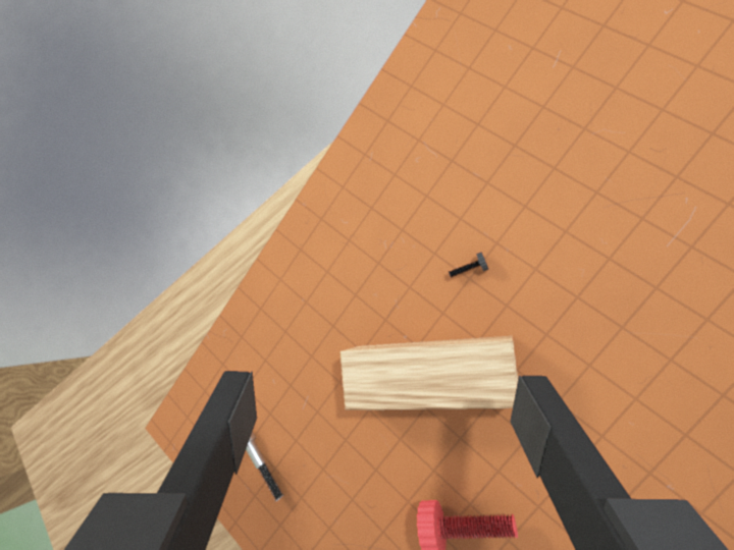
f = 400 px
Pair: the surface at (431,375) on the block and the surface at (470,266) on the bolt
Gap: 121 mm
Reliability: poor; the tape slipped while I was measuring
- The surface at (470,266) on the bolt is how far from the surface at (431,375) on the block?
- 72 mm
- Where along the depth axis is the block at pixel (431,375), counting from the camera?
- 227 mm
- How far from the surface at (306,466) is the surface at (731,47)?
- 362 mm
